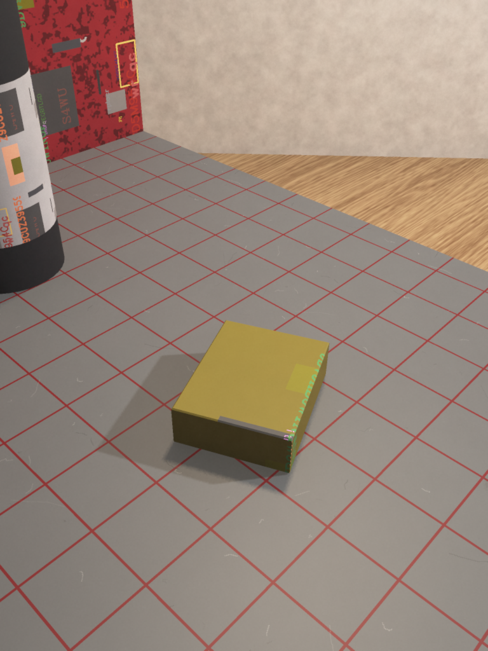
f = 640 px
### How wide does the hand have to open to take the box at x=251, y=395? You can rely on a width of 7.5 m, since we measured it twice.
That 7.5 m doesn't fit this picture. I'd estimate 7.5 cm.

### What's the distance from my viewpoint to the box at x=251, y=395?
37.2 cm

